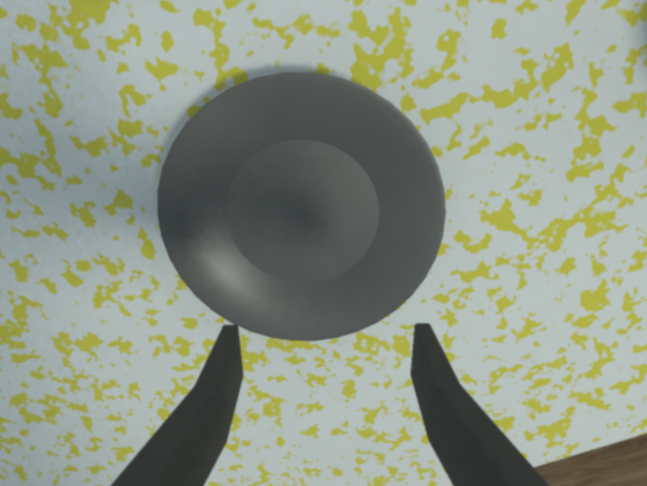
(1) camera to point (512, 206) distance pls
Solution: About 244 millimetres
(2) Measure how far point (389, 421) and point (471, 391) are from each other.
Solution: About 61 millimetres
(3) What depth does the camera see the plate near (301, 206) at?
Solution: About 240 millimetres
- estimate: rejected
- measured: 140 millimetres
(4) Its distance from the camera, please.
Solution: 140 millimetres
